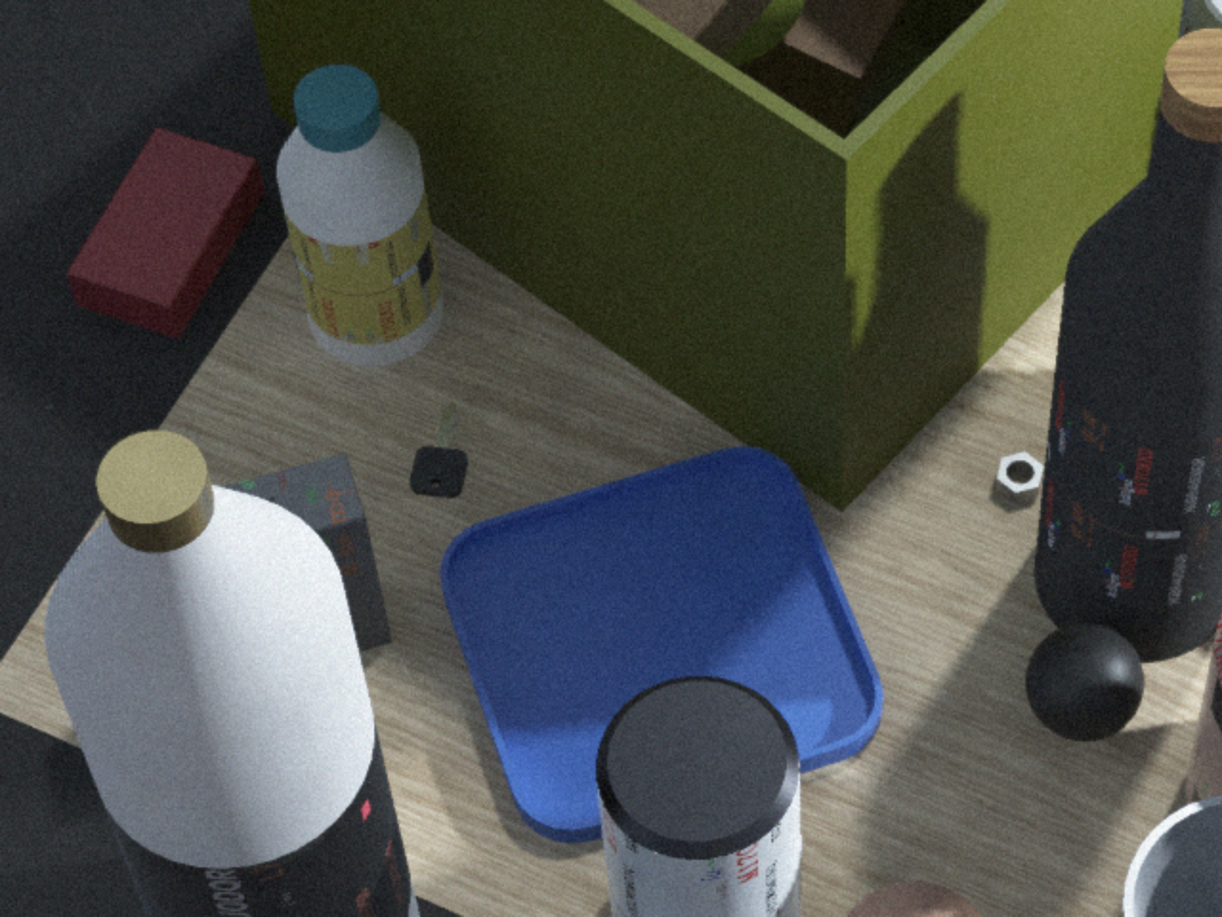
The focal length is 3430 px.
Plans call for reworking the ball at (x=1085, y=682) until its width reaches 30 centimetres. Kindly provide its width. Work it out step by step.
Distance ≈ 122.2 cm
Opposite edges: (1026, 682), (1142, 682)
Apparent size = 1142 − 1026 = 116 px
Physical size = distance × apparent size / focal length = 122.2 × 116 / 3430 = 4.1 cm
